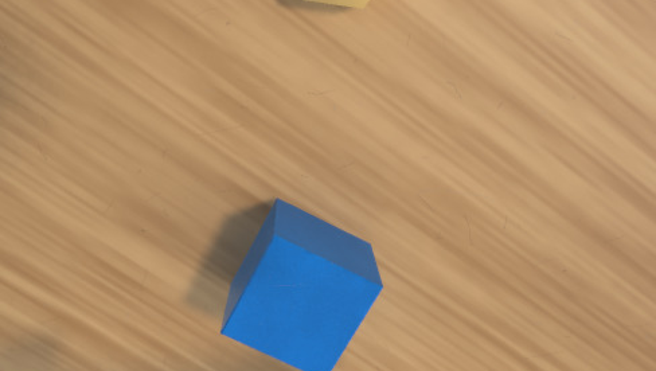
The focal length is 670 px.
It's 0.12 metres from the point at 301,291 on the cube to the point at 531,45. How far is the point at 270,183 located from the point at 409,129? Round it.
0.06 metres
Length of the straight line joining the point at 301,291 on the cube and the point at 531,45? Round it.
0.12 metres
